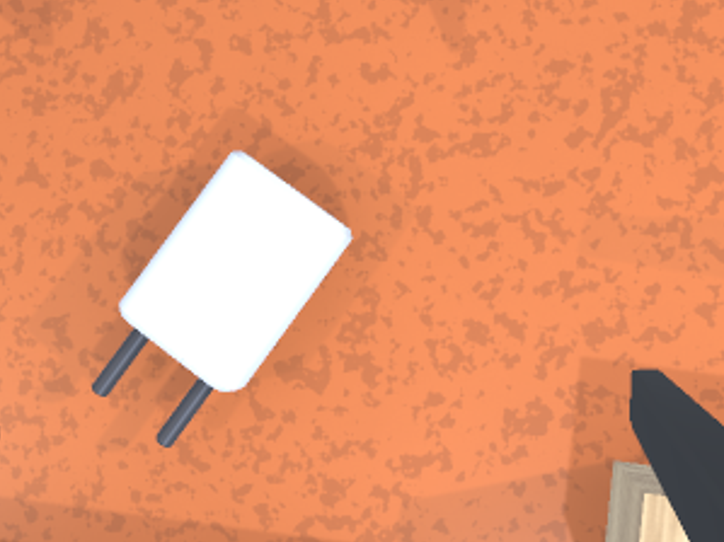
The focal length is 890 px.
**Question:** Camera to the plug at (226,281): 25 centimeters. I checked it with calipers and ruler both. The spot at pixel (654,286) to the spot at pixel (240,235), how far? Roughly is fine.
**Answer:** ~12 centimeters

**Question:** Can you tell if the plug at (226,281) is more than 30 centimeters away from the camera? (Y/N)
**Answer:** N

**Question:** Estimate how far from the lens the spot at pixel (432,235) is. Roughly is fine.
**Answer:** ~27 centimeters

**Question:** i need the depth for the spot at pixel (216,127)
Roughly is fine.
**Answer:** ~28 centimeters

